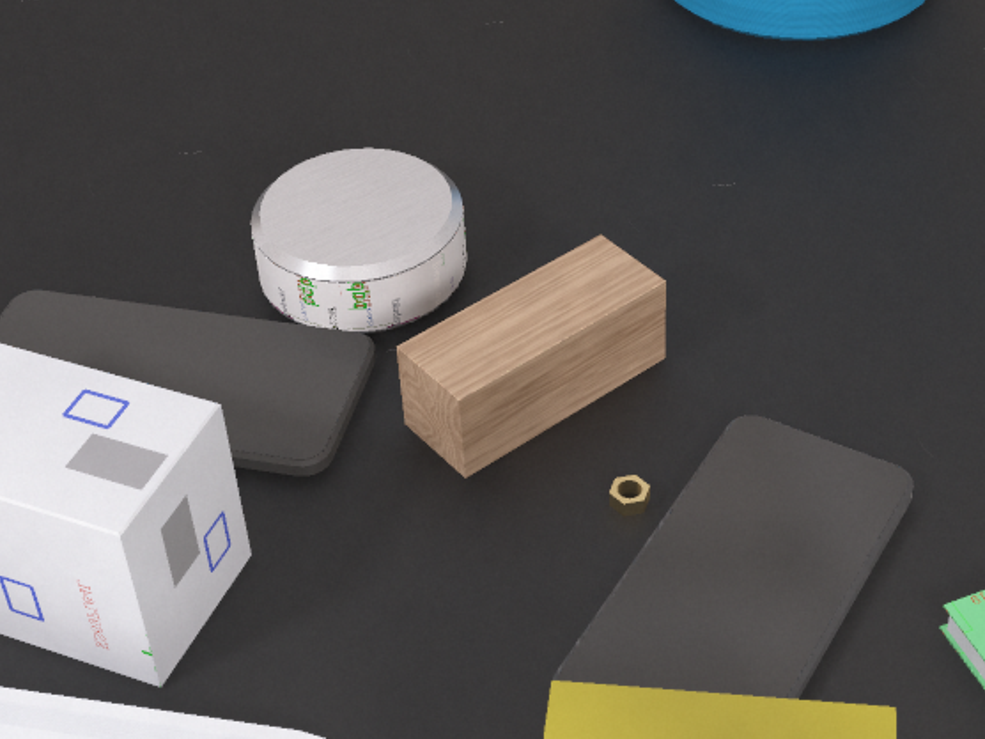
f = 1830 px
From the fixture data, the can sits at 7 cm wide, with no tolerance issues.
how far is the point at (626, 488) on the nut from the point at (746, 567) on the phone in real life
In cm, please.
4.9
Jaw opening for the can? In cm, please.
7
